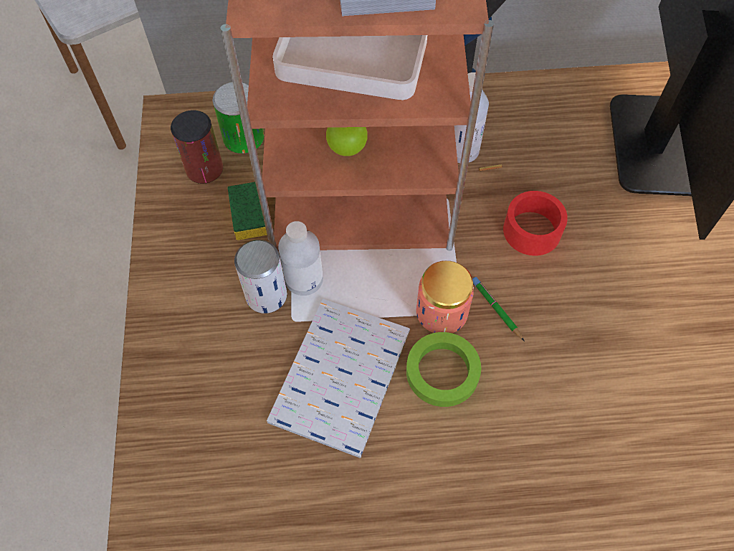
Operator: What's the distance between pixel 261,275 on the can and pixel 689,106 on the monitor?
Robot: 29.2 inches
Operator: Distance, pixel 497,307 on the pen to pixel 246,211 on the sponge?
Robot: 17.3 inches
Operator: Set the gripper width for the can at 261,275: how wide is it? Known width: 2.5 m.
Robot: I think there's been a mix-up: it looks like 2.5 inches, not 2.5 m.
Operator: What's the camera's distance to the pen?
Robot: 46.6 inches
